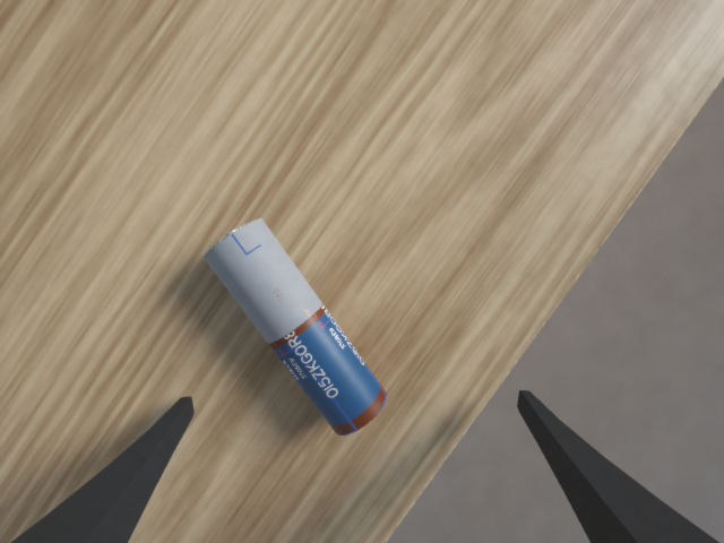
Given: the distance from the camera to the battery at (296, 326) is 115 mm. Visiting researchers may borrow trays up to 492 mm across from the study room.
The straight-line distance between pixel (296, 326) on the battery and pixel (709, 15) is 178 mm.
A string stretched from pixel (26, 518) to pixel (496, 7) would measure 233 mm.
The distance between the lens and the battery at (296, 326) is 115 mm.
